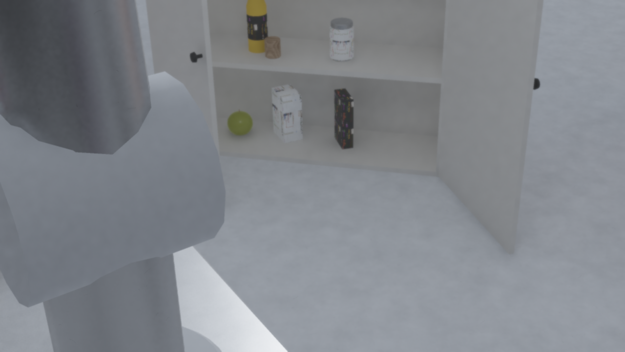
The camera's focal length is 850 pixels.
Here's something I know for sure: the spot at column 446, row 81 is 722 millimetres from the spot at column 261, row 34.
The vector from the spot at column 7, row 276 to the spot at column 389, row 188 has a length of 2608 millimetres.
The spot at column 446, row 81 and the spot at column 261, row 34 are 722 millimetres apart.
